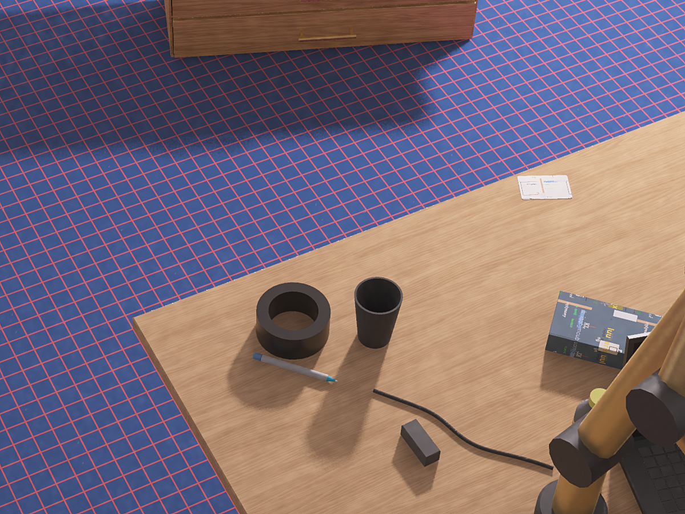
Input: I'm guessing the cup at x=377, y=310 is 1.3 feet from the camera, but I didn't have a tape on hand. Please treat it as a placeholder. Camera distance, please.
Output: Approximately 7.6 feet
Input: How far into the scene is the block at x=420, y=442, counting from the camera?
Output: Approximately 7.1 feet
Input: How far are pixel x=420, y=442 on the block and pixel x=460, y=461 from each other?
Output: Approximately 0.2 feet
